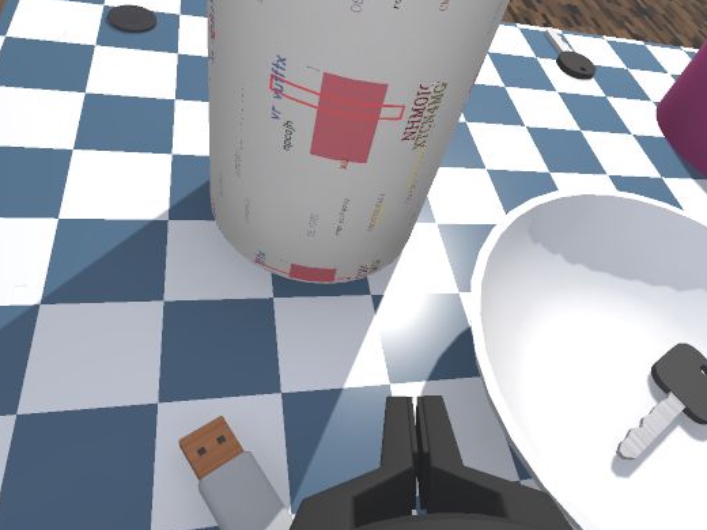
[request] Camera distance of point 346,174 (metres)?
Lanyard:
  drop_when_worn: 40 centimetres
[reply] about 0.139 m
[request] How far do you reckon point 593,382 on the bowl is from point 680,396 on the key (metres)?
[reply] about 0.028 m
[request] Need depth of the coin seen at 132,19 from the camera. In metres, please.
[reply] about 0.249 m
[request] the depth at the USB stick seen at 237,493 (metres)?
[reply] about 0.131 m
